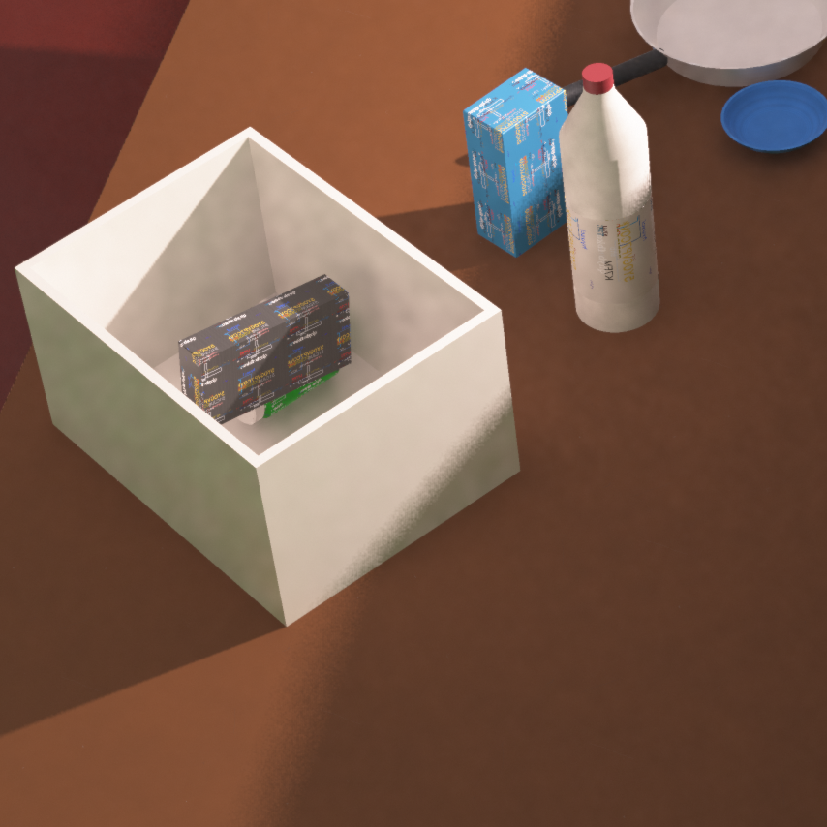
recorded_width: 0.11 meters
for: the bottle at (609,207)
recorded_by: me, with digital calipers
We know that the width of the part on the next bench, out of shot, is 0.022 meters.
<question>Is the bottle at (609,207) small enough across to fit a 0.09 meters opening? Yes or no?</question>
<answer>No</answer>
